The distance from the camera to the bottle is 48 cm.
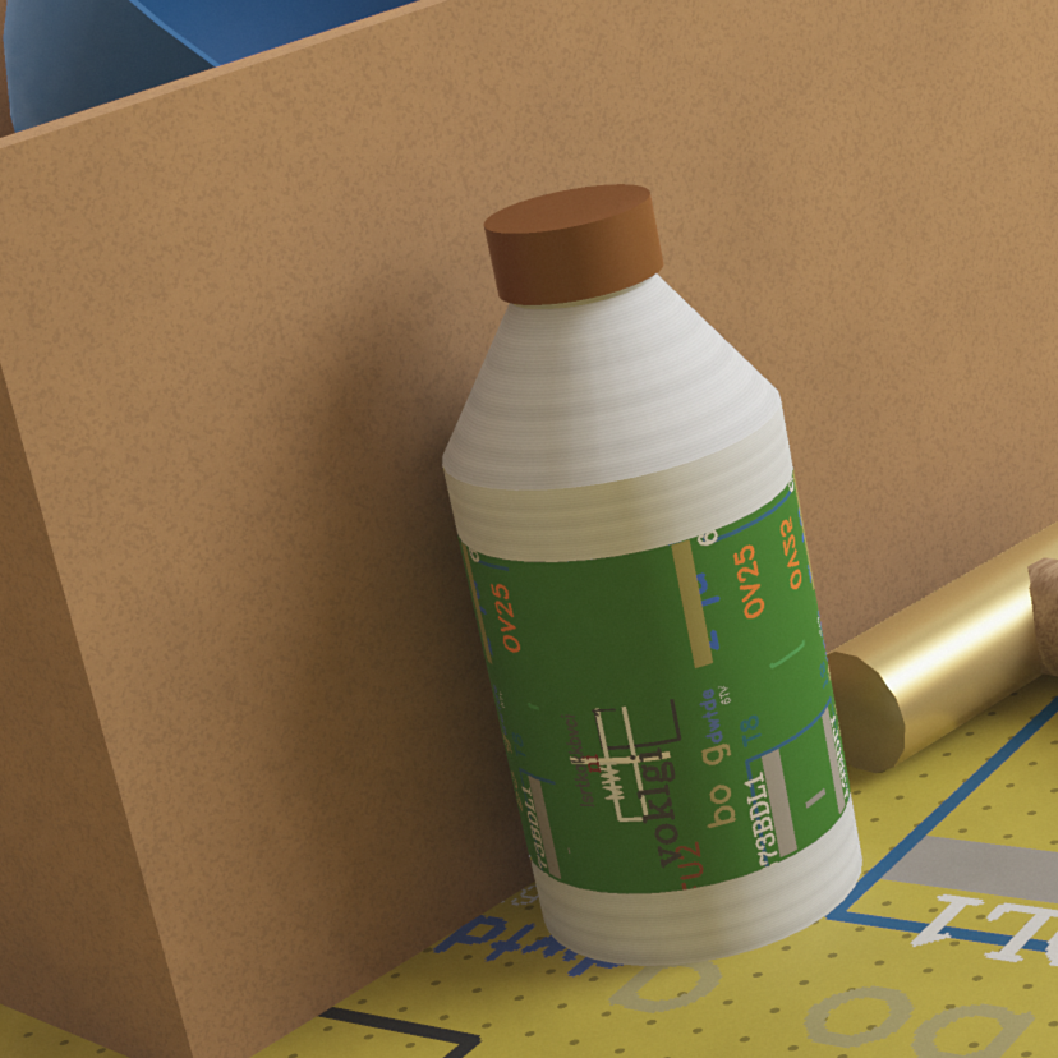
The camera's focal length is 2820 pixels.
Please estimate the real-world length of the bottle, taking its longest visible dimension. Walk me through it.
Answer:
Distance ≈ 48.0 cm (as stated)
Endpoints: (563, 190), (716, 958)
Size in the image = √((716 − 563)² + (958 − 190)²) = 783 px
Actual size = distance × size in the image / focal length = 48.0 × 783 / 2820 = 13.3 cm
